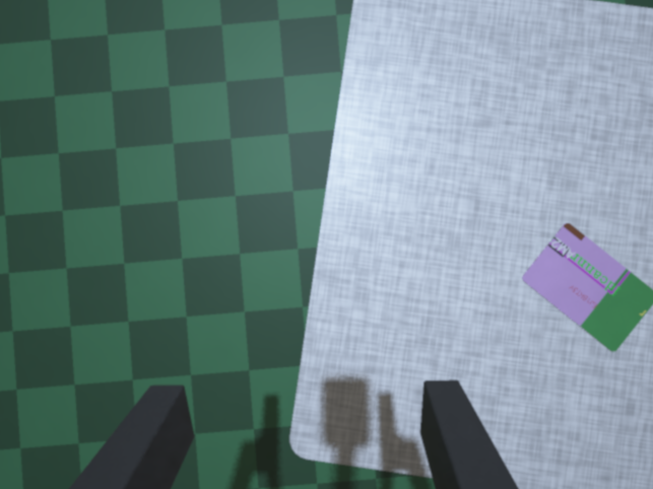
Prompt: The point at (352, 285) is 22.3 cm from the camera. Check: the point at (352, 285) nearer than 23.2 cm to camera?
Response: yes

